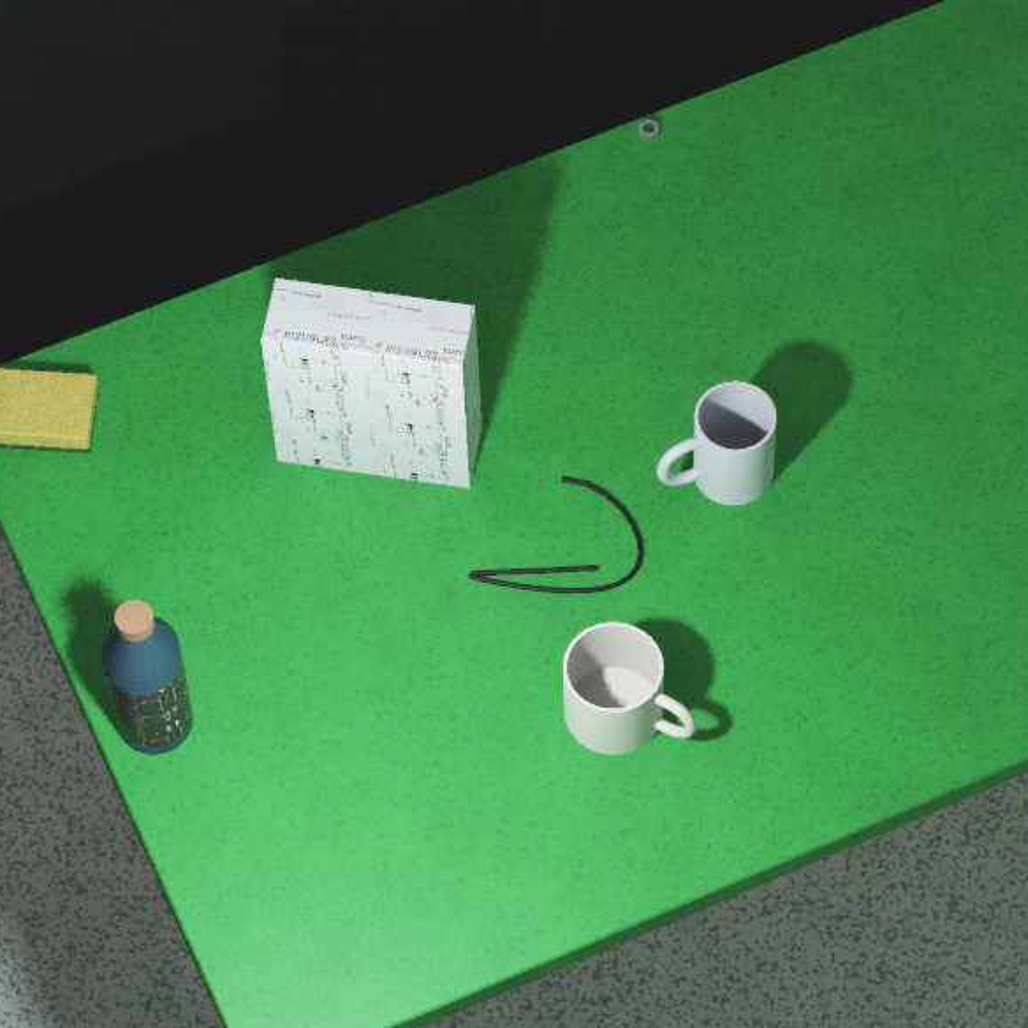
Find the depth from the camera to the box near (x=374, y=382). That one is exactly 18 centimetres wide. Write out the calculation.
Physical size: about 18.0 cm (your figure)
Edges: (264, 367), (480, 398)
Size in the image = sqrt((480 - 264)^2 + (398 - 367)^2) = 218 px
Focal length: about 4580 px
Distance from the camera = focal length * physical size / size in the image = 4580 * 18.0 / 218 = 378.2 cm
